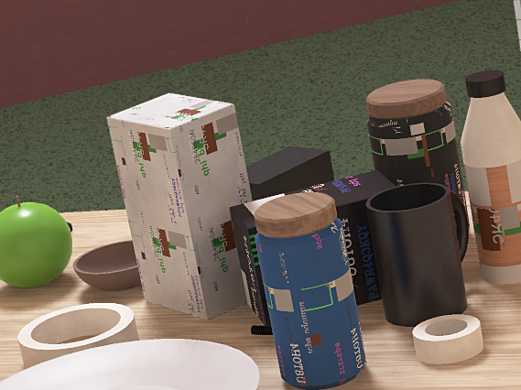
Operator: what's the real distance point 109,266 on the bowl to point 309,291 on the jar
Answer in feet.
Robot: 1.3 ft
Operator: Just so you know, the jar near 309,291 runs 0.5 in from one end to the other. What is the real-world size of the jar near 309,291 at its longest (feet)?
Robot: That 0.5 in doesn't fit this picture. I'd estimate 0.5 ft.
